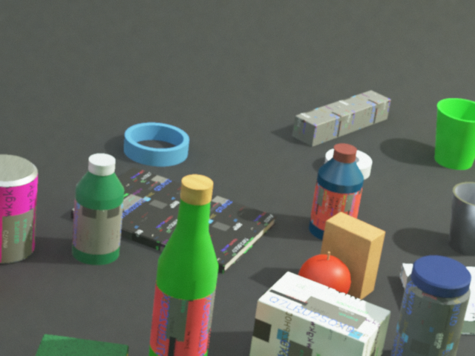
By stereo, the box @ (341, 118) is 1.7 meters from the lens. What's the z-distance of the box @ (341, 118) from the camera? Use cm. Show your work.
Depth ≈ 170.0 cm (from the question)
There's nothing to calculate: the depth is 170.0 cm.
